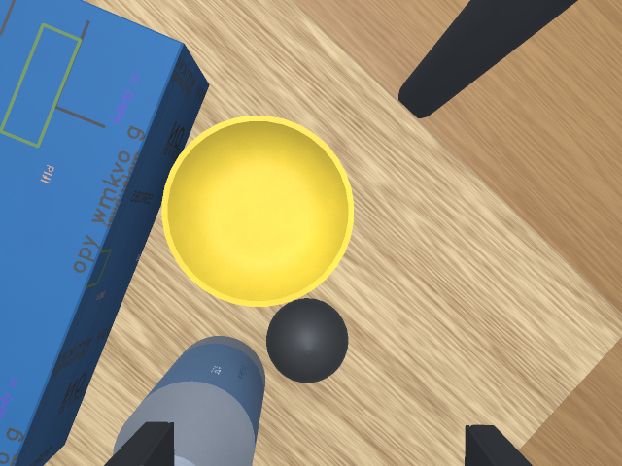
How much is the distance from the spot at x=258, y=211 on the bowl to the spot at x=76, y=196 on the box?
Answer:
around 89 millimeters
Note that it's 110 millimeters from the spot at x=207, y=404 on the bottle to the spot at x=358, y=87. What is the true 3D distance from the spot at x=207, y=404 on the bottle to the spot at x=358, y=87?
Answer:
110 millimeters
